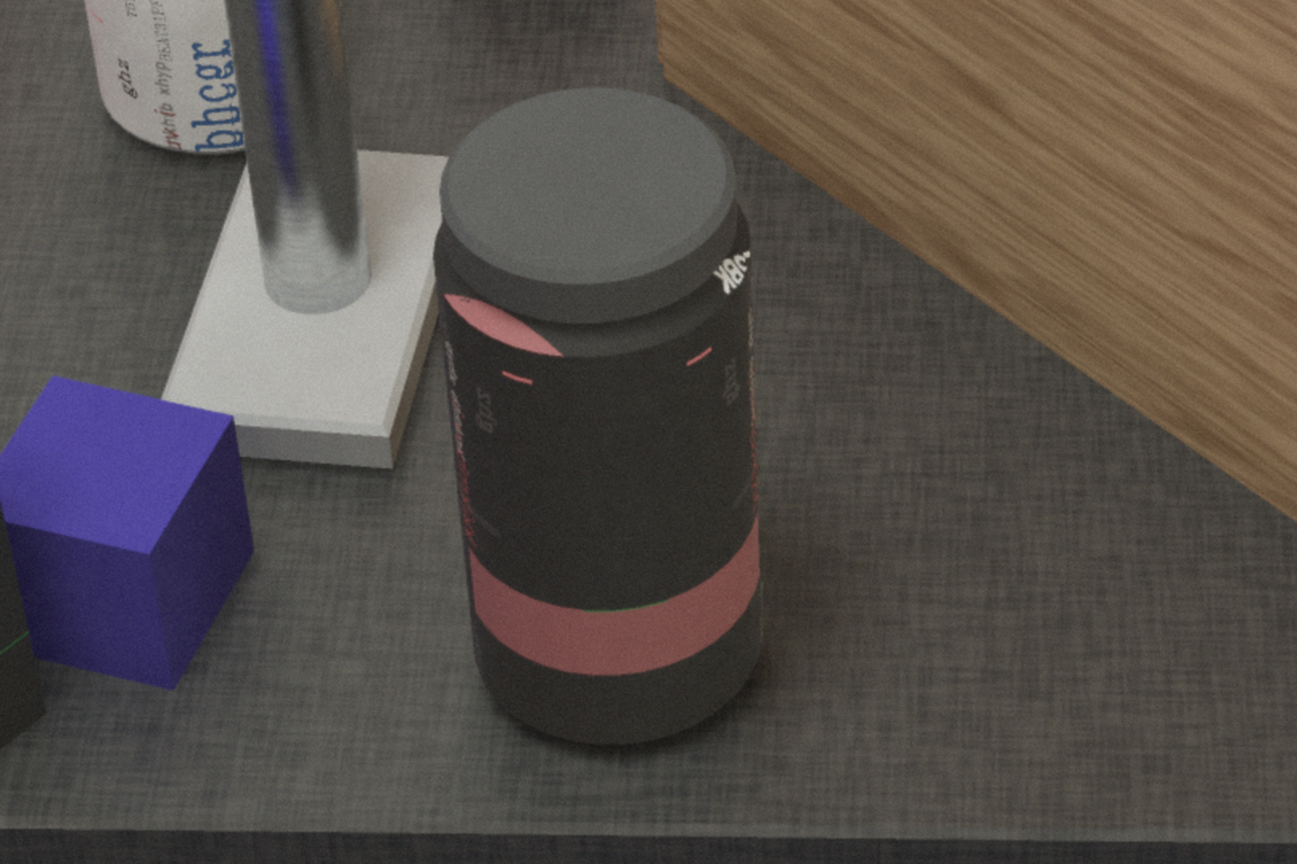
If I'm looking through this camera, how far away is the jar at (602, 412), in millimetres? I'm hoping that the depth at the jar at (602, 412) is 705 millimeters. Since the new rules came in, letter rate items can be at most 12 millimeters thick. Estimated at 820 millimeters.
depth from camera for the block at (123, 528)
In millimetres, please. I'd estimate 883 millimeters.
